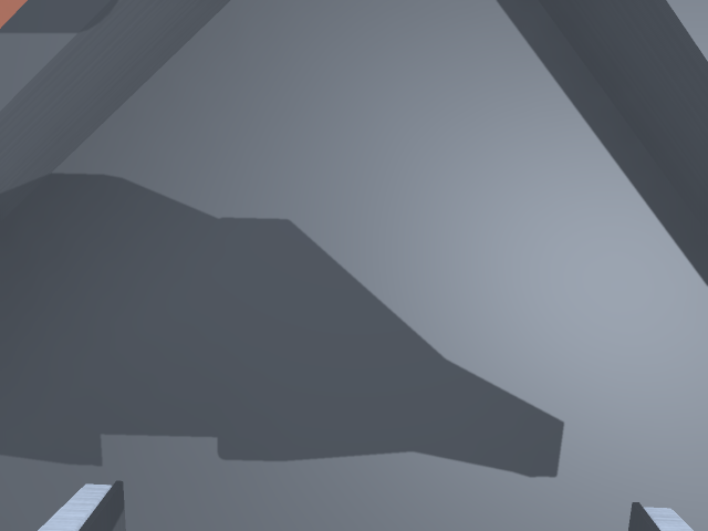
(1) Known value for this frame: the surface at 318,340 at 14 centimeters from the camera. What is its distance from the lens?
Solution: The depth is 14 centimeters.
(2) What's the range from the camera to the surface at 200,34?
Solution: It's 12.4 centimeters away.
